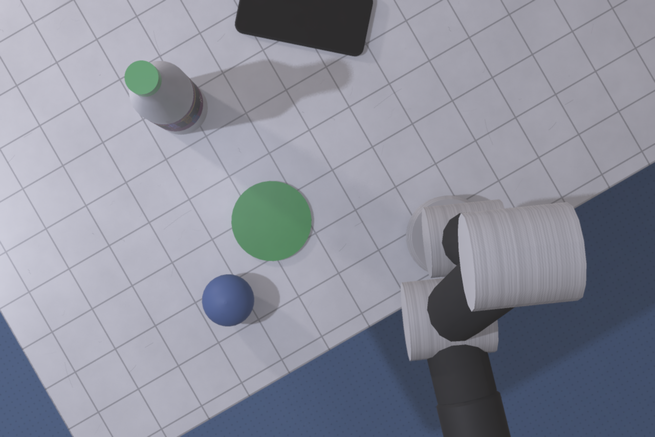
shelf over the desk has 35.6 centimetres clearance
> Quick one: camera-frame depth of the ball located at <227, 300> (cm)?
The camera is 103 cm from the ball located at <227, 300>.
